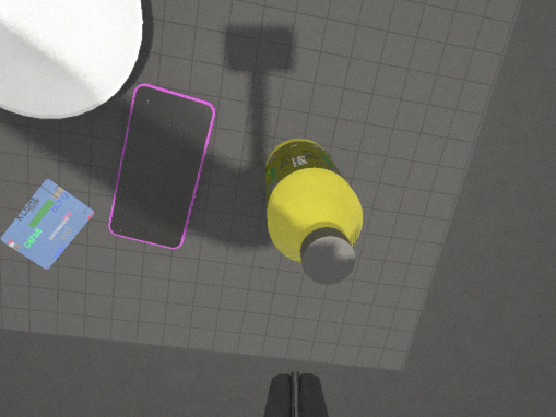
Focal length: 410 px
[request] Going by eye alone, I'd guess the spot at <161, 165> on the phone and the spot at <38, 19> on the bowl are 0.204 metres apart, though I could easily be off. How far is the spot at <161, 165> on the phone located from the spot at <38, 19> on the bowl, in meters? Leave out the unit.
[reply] 0.158
